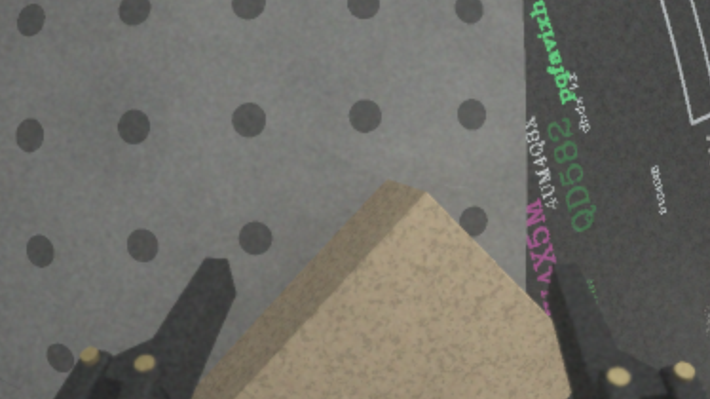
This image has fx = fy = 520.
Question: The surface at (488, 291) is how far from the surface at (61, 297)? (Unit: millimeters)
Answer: The Euclidean distance from the surface at (61, 297) to the surface at (488, 291) measures 176 mm.

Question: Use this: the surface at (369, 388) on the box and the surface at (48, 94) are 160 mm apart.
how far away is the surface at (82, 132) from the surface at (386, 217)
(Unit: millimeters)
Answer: From the surface at (386, 217) to the surface at (82, 132) it is 120 mm.

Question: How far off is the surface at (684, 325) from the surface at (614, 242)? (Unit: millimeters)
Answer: The vector from the surface at (614, 242) to the surface at (684, 325) has a length of 81 mm.

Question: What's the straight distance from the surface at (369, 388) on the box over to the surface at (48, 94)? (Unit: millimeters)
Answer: As the crow flies, the surface at (369, 388) on the box to the surface at (48, 94) is 160 mm.

